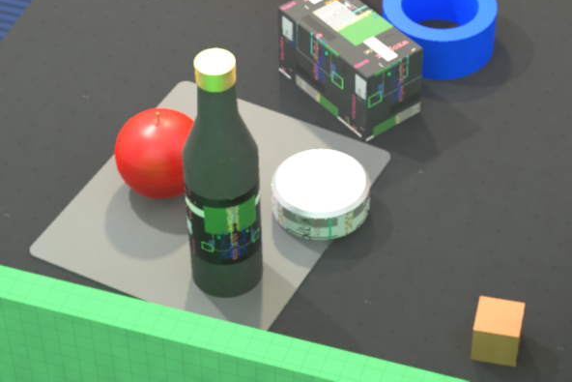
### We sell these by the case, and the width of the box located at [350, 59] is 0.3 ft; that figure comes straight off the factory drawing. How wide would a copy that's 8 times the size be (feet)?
2.4

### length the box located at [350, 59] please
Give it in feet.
0.5

